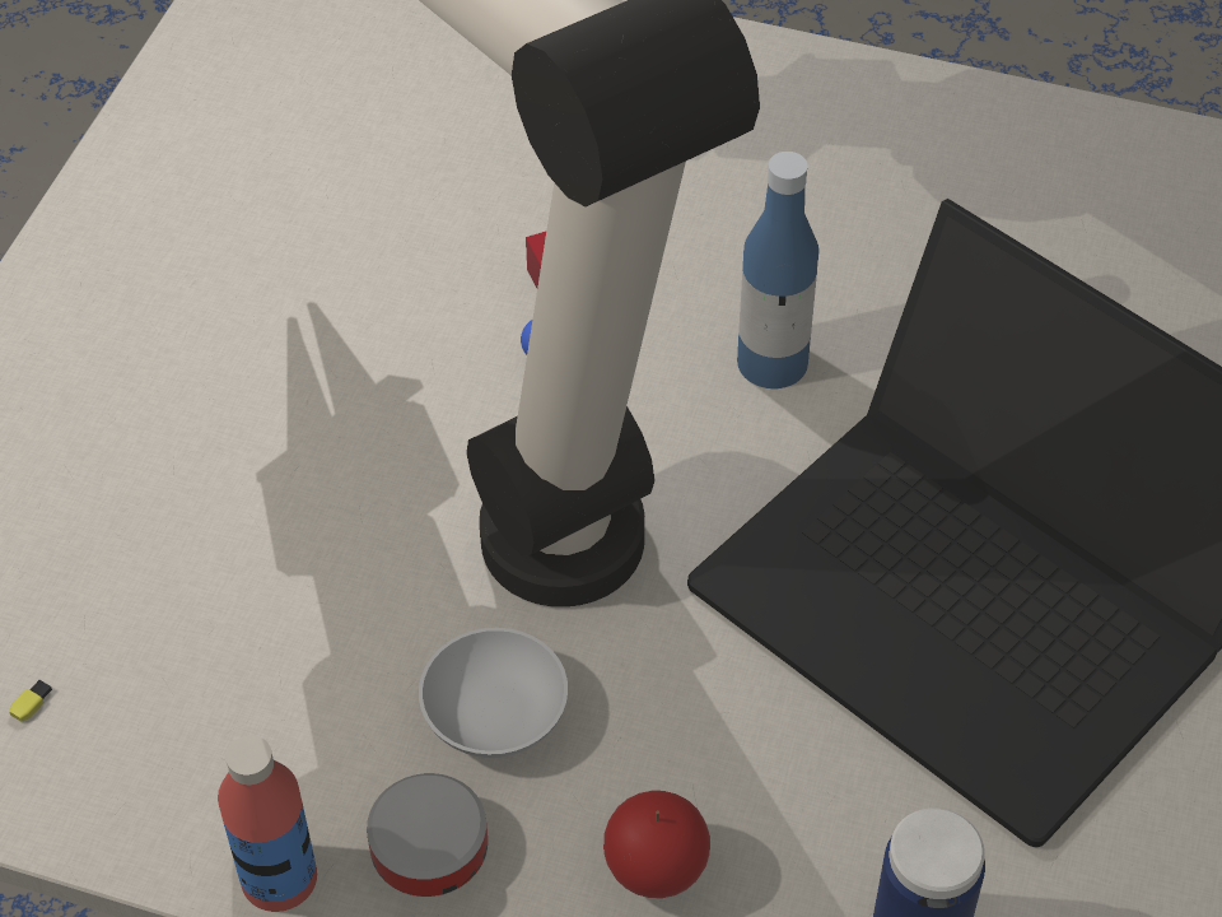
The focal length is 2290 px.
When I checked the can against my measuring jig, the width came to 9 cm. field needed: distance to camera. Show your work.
True size ≈ 9.0 cm (from the question)
Endpoints: (367, 834), (486, 834)
Apparent size = 486 - 367 = 119 px
Distance from the camera = focal length · true size / apparent size = 2290 · 9.0 / 119 = 173.2 cm
